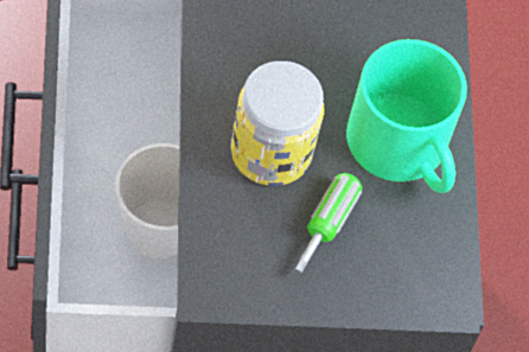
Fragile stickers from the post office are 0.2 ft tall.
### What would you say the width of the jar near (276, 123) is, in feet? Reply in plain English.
Close to 0.2 ft.

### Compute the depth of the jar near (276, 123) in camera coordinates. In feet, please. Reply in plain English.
Roughly 5.5 ft from the viewpoint.

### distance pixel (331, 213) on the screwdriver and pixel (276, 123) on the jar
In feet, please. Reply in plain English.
They're about 0.3 ft apart.

